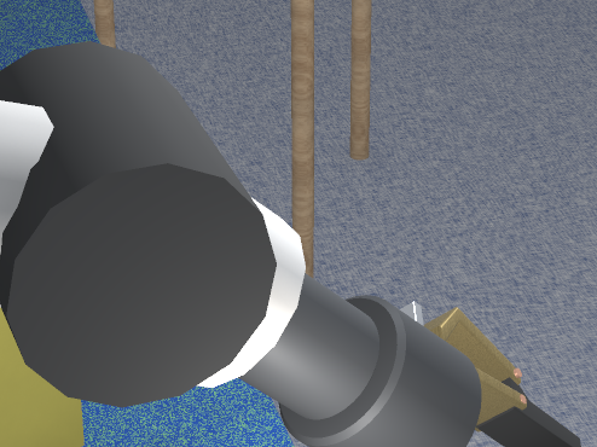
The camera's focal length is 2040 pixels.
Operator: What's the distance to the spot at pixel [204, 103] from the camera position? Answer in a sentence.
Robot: I'd say 314.9 centimetres.
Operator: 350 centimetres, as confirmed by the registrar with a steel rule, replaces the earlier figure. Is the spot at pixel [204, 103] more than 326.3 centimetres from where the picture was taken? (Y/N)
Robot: Y
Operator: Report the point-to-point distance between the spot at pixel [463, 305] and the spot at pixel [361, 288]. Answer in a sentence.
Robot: I get 15.2 centimetres.
